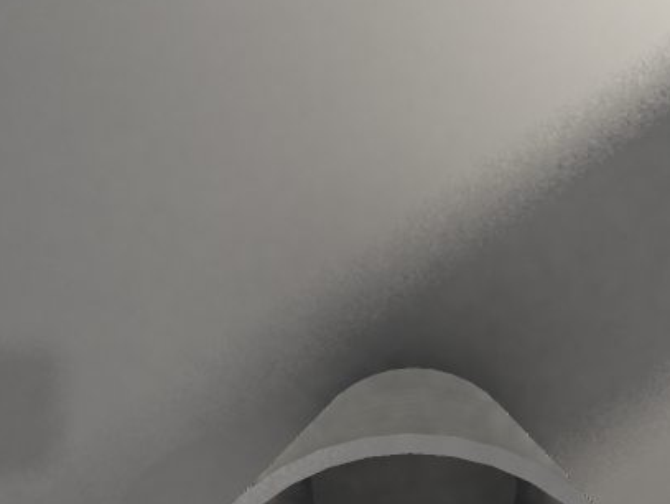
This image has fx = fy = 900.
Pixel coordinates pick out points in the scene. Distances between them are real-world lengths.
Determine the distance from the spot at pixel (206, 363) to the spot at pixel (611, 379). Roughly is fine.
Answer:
0.09 m
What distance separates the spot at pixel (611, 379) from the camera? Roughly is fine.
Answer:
0.2 m
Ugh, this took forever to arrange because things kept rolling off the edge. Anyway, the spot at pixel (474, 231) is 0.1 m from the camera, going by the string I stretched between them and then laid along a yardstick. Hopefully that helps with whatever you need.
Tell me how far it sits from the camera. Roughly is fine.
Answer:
0.1 m
